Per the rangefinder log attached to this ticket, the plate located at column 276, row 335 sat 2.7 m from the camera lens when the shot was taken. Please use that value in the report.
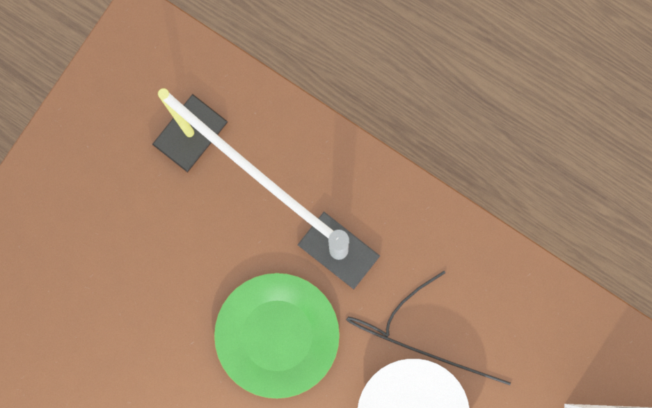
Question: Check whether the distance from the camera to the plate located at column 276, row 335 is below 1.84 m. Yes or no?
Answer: No.

